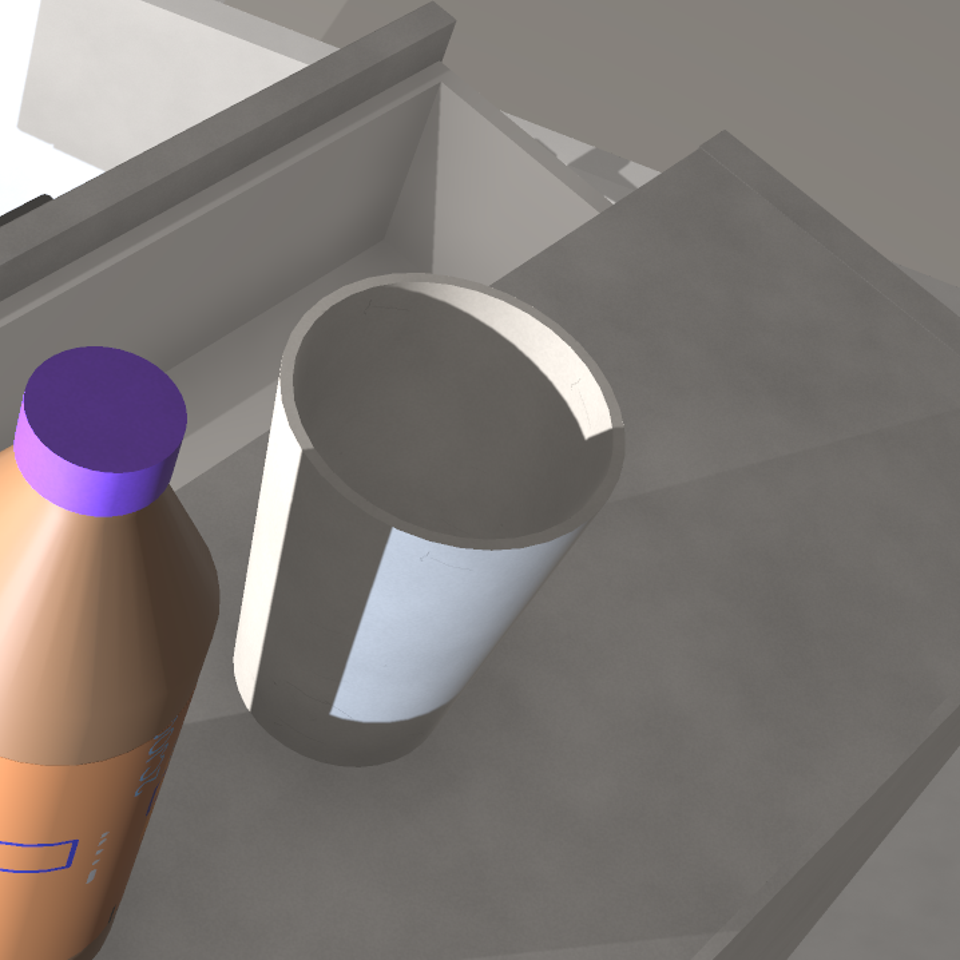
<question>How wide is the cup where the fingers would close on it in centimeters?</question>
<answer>7.5</answer>
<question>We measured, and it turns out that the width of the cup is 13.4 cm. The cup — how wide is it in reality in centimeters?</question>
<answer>13.4</answer>
